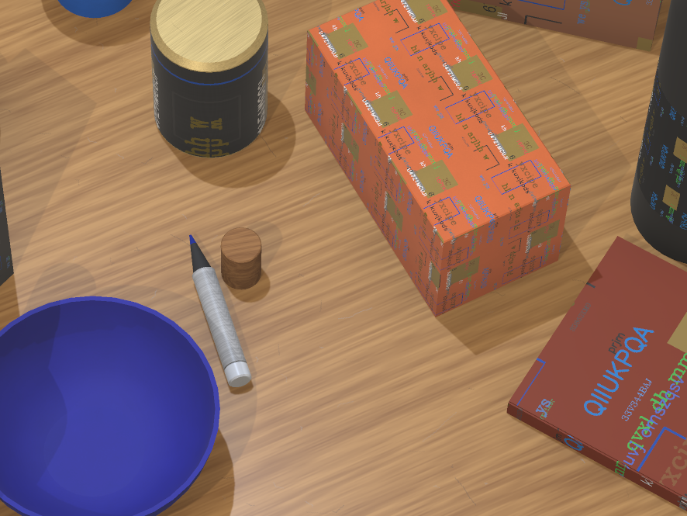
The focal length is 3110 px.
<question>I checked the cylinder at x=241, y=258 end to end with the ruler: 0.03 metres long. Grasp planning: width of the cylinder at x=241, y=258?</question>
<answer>approximately 0.02 metres</answer>
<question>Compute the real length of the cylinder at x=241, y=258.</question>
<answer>0.03 metres</answer>
